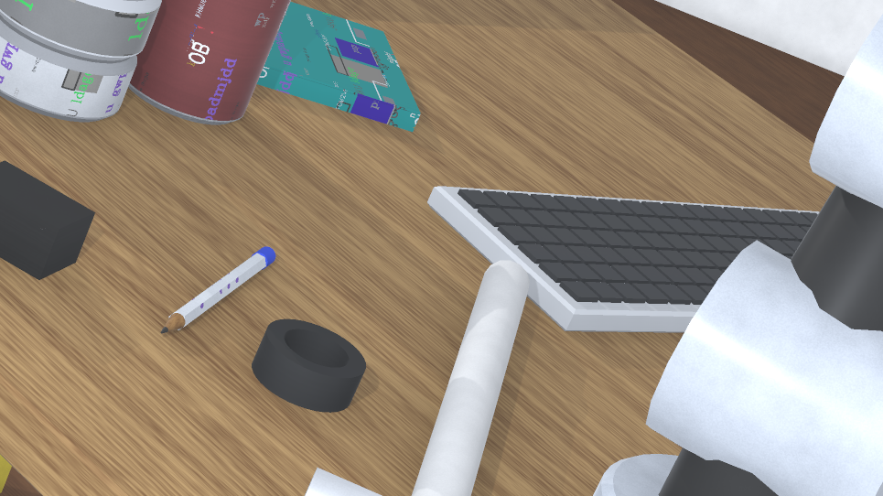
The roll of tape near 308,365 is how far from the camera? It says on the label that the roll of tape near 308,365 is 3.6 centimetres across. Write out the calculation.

Actual size = 3.6 cm, as given
Edge pixels: (259, 344), (357, 387)
Size in pixels = √((357 − 259)² + (387 − 344)²) = 107 px
Focal length ≈ 2610 px
Depth = focal length × actual size / size in pixels = 2610 × 3.6 / 107 = 87.8 cm
